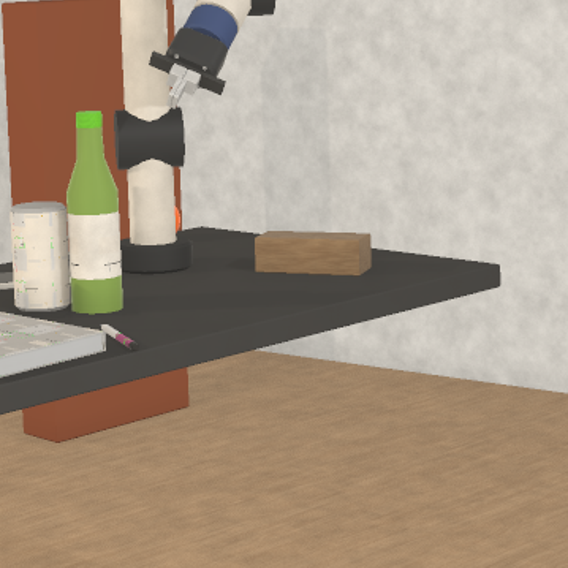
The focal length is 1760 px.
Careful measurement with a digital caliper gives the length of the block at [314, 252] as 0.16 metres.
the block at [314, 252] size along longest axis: 0.16 metres
